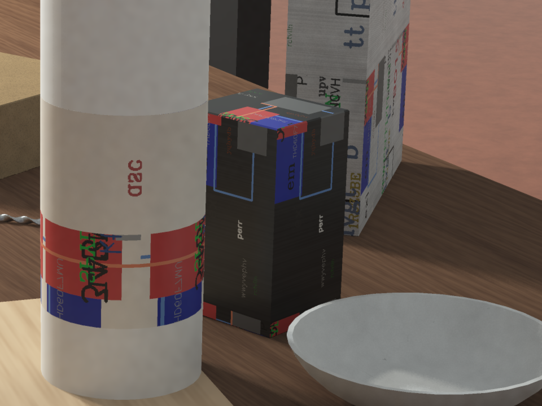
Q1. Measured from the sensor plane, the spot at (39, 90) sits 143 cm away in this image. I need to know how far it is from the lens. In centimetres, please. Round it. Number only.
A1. 143

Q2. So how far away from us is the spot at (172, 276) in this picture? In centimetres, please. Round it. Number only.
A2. 100

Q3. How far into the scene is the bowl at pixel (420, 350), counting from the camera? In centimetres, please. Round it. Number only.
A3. 108

